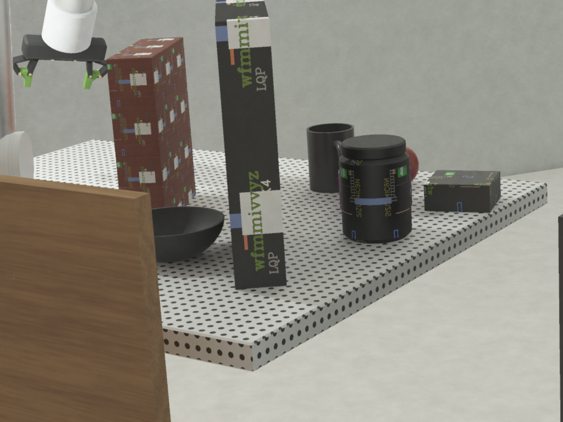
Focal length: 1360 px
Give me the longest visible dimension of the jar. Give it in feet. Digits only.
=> 0.4
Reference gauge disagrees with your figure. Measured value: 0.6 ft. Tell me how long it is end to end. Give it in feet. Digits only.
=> 0.6
